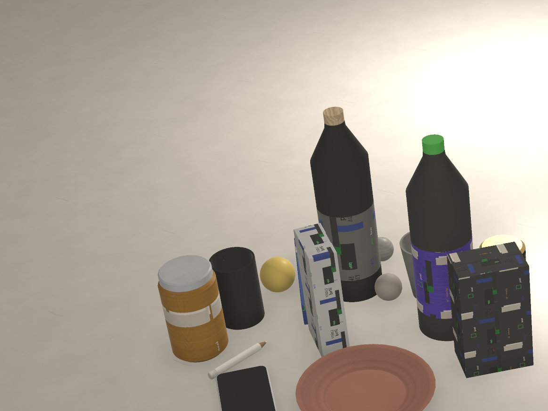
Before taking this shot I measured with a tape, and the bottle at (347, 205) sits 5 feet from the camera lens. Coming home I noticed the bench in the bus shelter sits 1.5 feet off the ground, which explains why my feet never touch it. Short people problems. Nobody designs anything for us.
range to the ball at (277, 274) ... 5 feet
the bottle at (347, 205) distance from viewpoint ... 5 feet
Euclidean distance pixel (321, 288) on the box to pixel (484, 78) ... 3 feet
